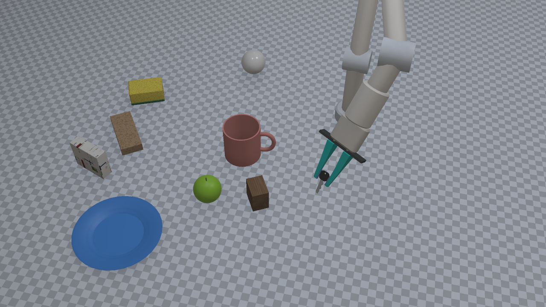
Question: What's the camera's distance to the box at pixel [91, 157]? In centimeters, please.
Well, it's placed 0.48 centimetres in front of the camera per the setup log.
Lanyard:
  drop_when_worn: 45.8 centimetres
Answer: That 0.48 centimetres doesn't fit this picture. I'd estimate 124.3 centimetres.

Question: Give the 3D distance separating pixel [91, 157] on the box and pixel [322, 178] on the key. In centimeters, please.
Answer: 52.4 centimetres

